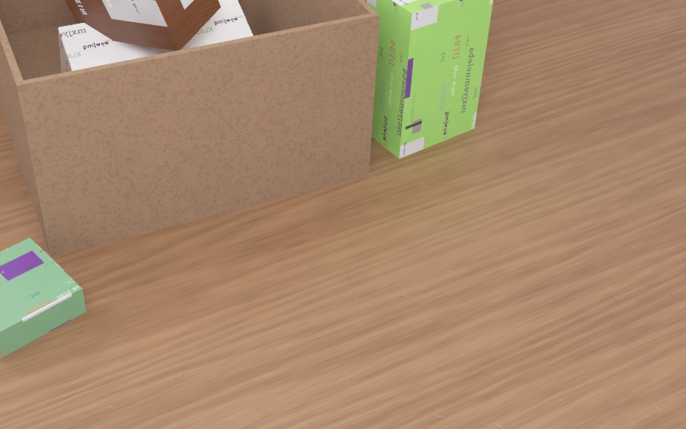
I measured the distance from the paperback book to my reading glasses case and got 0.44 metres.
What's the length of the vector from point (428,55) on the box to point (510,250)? About 0.192 metres
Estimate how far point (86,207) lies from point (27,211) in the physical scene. About 0.092 metres
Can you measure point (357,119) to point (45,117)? About 0.277 metres
